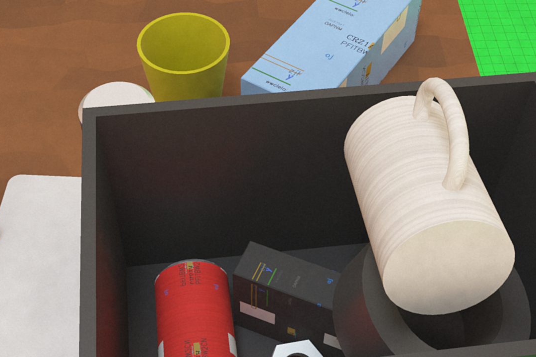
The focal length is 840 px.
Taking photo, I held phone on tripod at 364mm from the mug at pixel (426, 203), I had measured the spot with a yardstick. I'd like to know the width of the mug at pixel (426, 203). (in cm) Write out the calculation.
Depth ≈ 36.4 cm, as given
Edges: (365, 224), (481, 180)
Size in pixels = sqrt((481 - 365)^2 + (224 - 180)^2) = 124 px
Physical size = depth * size in pixels / focal length = 36.4 * 124 / 840 = 5.4 cm
